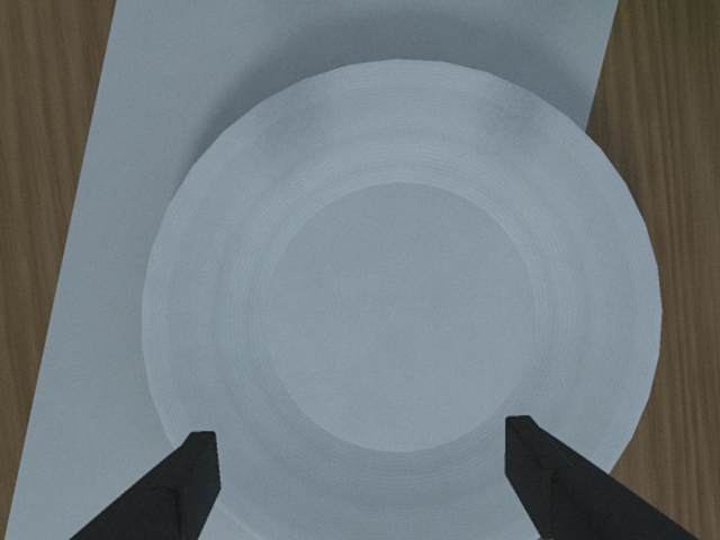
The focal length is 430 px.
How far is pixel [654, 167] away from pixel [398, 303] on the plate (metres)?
0.146
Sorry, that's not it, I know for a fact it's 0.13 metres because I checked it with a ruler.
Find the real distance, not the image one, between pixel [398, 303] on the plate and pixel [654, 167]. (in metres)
0.13
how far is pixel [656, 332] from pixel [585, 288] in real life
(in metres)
0.031
